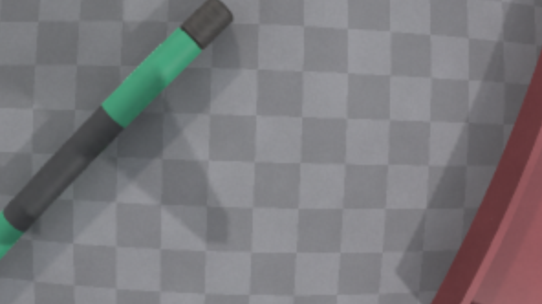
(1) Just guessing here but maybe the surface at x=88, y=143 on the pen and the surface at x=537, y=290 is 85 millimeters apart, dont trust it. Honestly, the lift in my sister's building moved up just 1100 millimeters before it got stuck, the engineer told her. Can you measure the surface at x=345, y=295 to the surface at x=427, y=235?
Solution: approximately 34 millimeters
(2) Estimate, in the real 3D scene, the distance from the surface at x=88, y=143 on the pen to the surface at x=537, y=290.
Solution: approximately 162 millimeters
